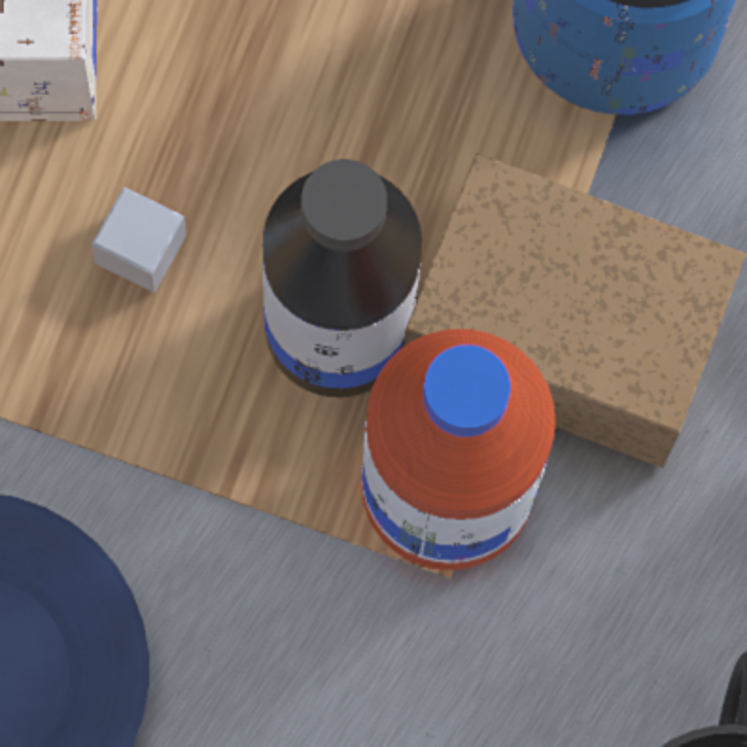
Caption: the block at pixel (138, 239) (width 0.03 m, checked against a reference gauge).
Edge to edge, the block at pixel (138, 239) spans 0.03 m.
